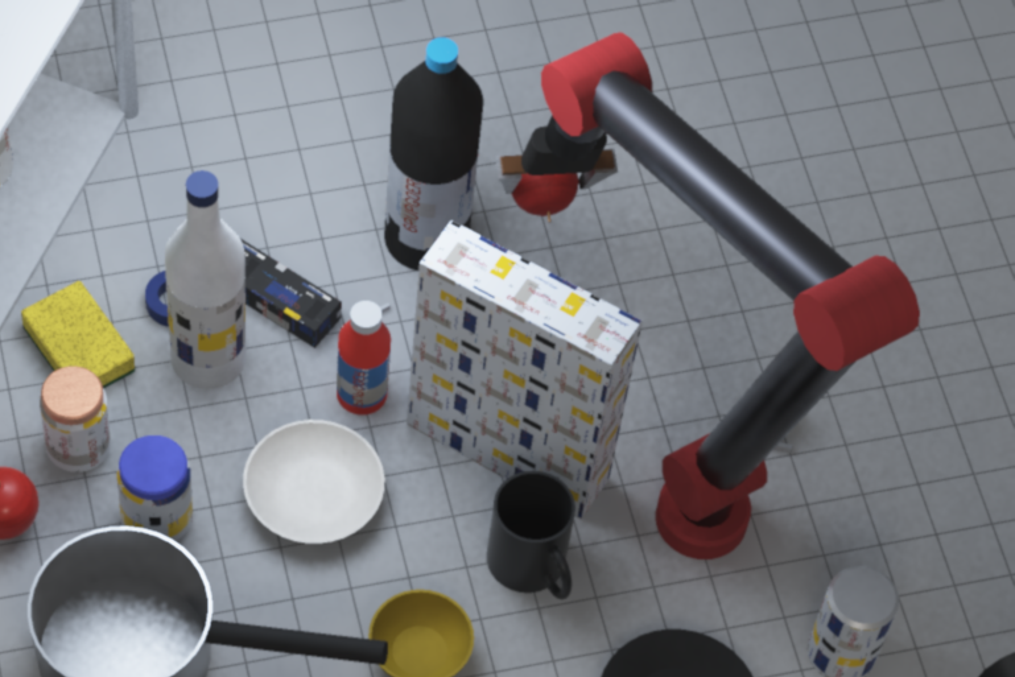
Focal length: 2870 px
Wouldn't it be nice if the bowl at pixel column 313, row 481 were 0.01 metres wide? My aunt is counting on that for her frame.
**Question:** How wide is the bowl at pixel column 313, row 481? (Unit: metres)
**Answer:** 0.14 m

